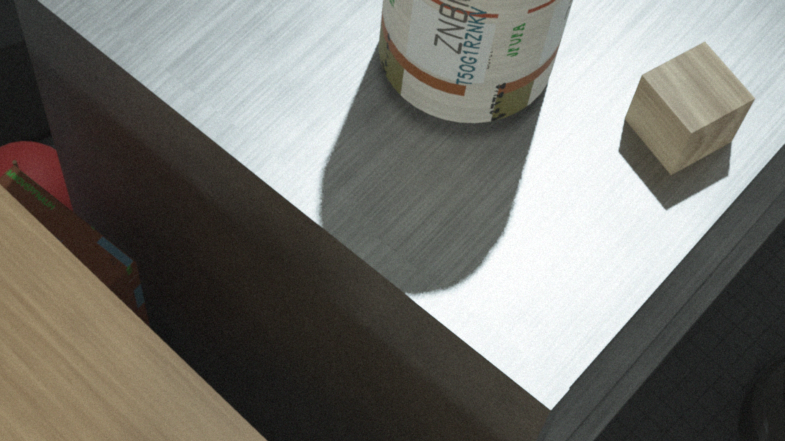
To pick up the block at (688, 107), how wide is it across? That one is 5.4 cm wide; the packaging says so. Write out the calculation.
Physical size ~ 5.4 cm (as stated)
Answer: 5.4 cm
